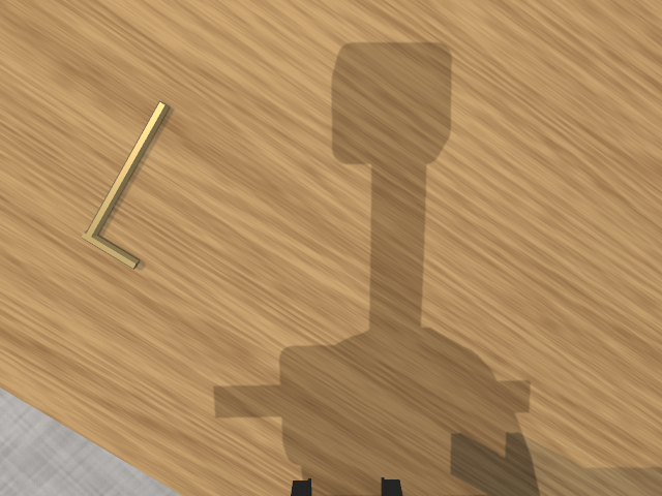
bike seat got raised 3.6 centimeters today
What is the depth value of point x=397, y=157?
18.4 centimeters
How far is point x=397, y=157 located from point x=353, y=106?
2.4 centimeters
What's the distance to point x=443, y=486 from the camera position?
20.5 centimeters
